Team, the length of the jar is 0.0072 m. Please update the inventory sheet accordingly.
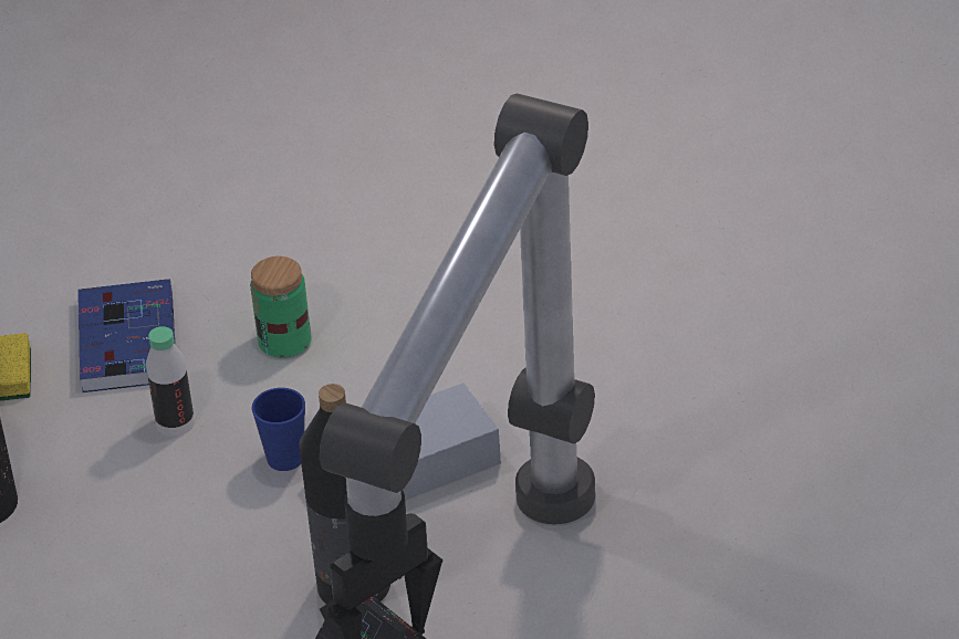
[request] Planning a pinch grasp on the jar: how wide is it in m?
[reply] around 0.07 m
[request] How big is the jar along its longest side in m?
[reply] It looks closer to 0.13 m, so I'd double-check that 0.0072 m.
